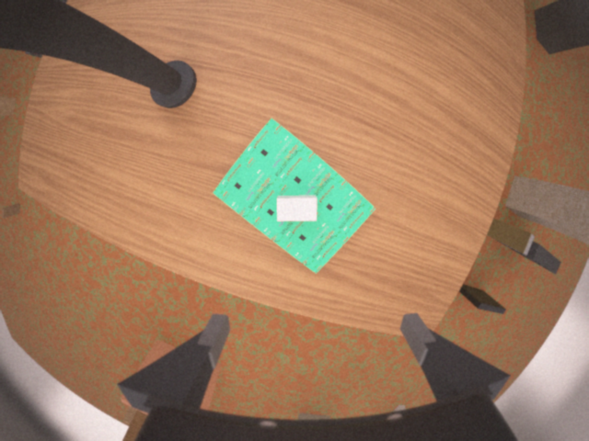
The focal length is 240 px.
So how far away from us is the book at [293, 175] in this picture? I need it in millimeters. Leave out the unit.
386
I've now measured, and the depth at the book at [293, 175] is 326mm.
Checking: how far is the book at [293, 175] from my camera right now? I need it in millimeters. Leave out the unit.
326
